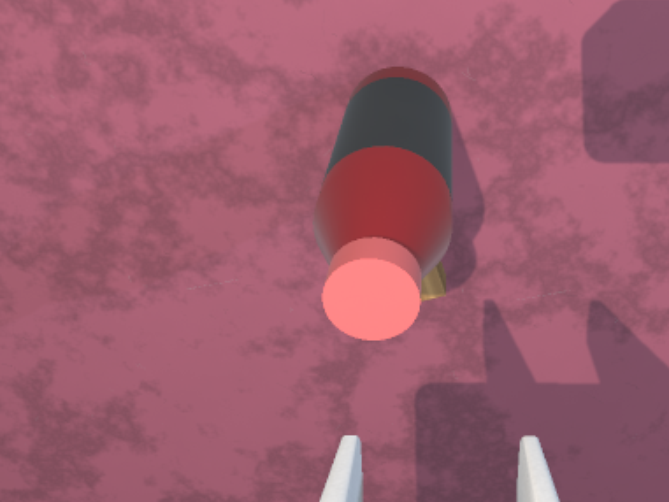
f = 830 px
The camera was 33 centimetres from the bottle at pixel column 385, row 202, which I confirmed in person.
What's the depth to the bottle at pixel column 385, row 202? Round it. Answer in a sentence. The depth is 33 centimetres.
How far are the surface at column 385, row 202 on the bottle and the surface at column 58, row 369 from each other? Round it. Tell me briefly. Straight line: 35 centimetres.
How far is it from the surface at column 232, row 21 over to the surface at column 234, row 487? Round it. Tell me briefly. Straight line: 35 centimetres.
